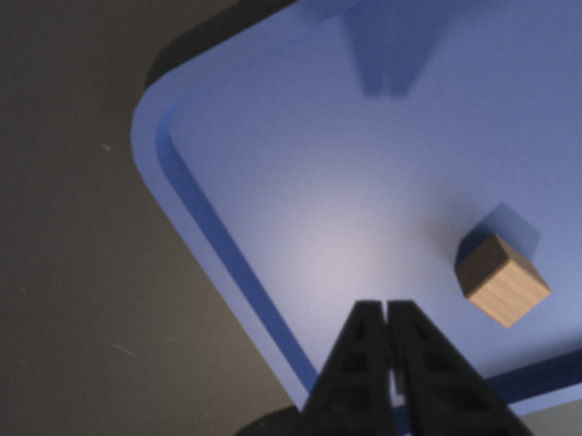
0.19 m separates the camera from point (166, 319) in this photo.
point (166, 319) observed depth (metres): 0.19
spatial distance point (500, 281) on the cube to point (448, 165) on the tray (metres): 0.04
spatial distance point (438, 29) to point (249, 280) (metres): 0.11
